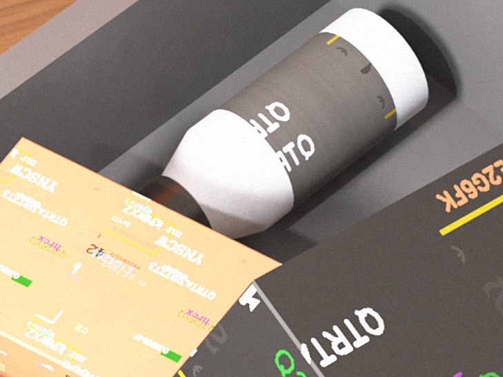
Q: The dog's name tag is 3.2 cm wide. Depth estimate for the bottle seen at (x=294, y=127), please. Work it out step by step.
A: Real span ≈ 4.2 cm
Edge pixels: (247, 86), (323, 185)
Span in the image = √((323 - 247)² + (185 - 86)²) = 125 px
Focal length ≈ 3290 px
Distance from the camera = focal length · real span / span in the image = 3290 · 4.2 / 125 = 110.5 cm
